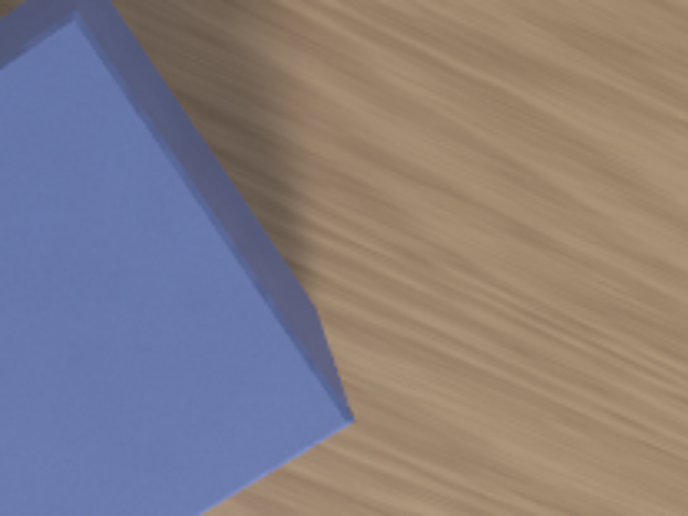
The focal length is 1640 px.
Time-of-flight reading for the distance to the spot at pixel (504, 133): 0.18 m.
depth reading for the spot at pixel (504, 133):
0.18 m
